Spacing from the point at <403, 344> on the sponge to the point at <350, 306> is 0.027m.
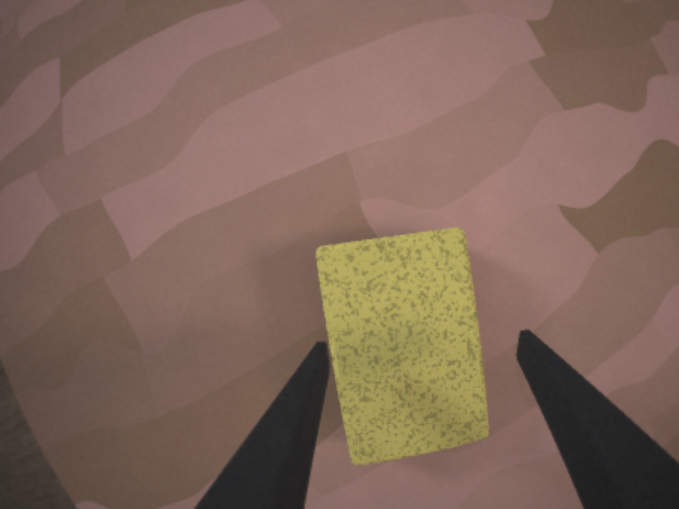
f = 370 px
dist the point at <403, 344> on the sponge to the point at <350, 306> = 0.027m.
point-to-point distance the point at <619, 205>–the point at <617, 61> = 0.113m.
